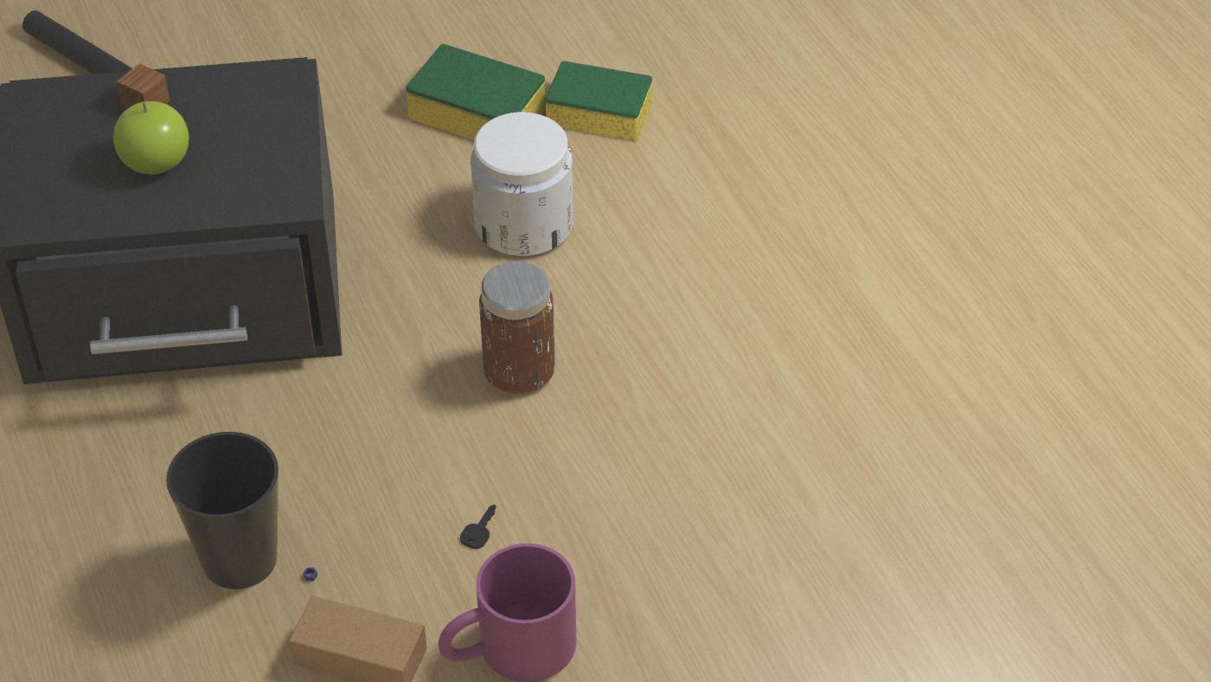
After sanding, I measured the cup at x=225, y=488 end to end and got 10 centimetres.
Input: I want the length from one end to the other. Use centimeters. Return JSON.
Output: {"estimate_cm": 10}
